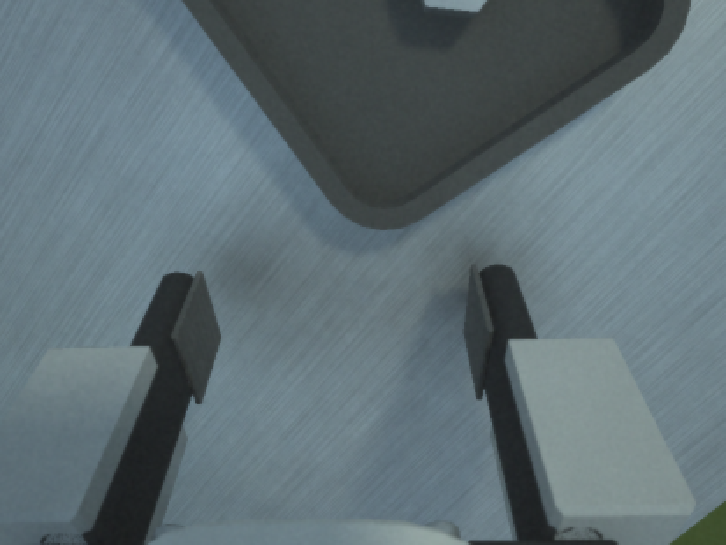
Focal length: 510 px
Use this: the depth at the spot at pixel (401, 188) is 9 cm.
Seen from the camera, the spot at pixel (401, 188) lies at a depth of 9 cm.
